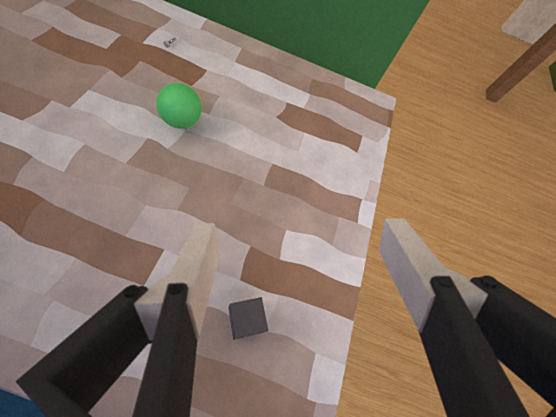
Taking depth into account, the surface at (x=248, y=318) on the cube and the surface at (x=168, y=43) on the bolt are 0.44 m apart.
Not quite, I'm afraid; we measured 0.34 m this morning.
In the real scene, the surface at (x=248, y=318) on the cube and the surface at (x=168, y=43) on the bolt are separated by 0.34 m, point to point.
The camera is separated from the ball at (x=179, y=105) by 0.27 m.
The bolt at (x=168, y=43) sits 0.35 m from the camera.
